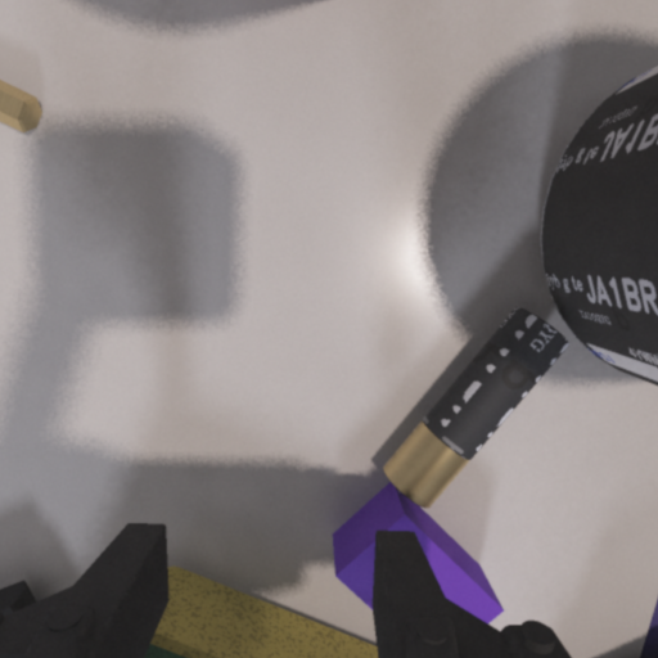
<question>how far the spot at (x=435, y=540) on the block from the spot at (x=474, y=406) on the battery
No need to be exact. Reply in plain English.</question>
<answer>Roughly 0.03 metres.</answer>
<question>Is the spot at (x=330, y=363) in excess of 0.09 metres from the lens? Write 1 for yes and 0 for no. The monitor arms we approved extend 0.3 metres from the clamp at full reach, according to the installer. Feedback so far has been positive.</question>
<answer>1</answer>
